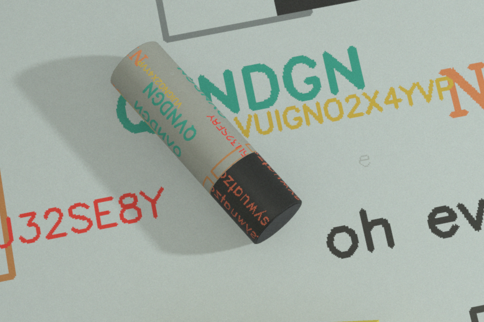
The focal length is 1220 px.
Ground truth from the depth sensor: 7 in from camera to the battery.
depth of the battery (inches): 7
